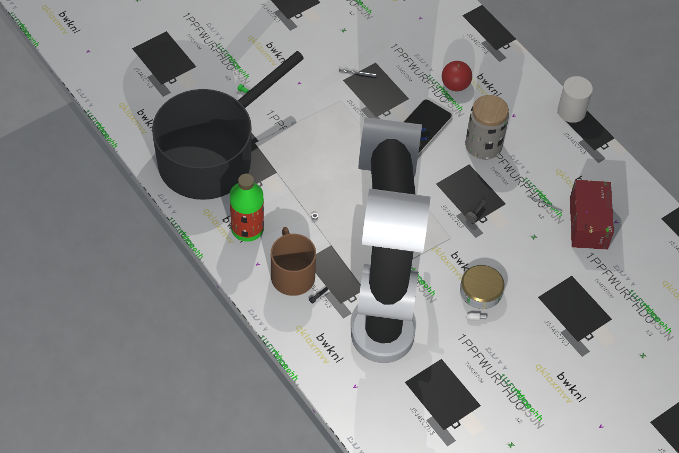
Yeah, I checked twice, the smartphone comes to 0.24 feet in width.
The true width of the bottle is 0.2 feet.
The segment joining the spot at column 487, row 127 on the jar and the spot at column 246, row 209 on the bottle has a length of 1.7 feet.
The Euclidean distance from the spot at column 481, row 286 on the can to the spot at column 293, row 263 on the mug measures 1.2 feet.
